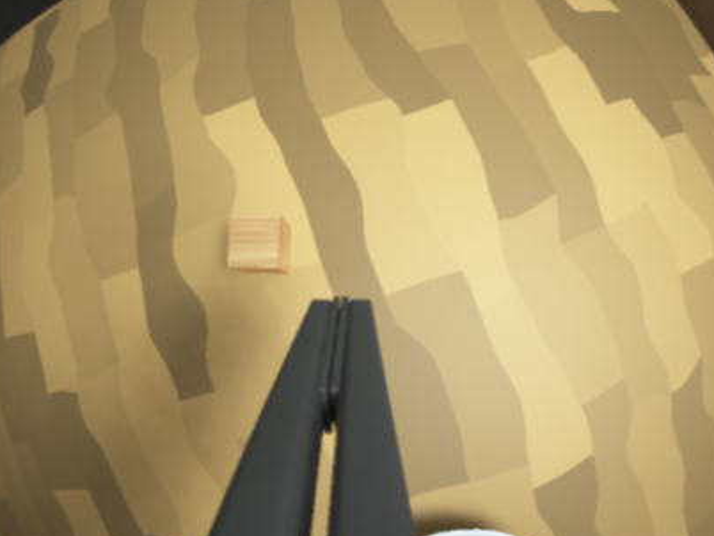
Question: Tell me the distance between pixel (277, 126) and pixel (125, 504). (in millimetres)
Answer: 307 mm

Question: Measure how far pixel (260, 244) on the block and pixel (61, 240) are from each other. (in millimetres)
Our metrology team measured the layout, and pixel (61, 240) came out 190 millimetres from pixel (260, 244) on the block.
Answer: 190 mm

